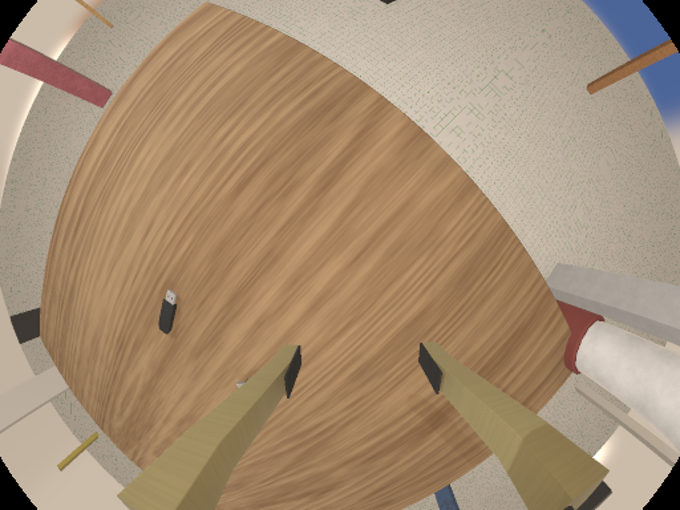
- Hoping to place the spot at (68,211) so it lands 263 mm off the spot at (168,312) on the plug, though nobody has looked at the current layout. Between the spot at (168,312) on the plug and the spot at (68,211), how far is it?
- Roughly 284 mm.
